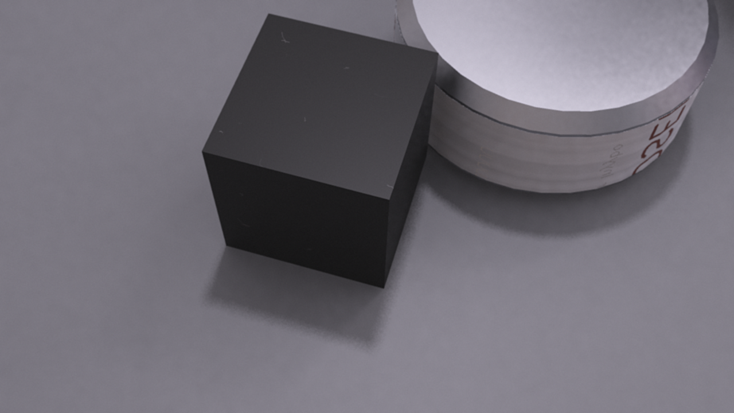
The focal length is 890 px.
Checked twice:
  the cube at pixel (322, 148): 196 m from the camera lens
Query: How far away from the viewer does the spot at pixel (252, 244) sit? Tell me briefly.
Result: Looks like 226 millimeters.
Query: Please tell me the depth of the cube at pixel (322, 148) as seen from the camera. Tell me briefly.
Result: 196 m can't be right. It looks like about 196 millimeters.
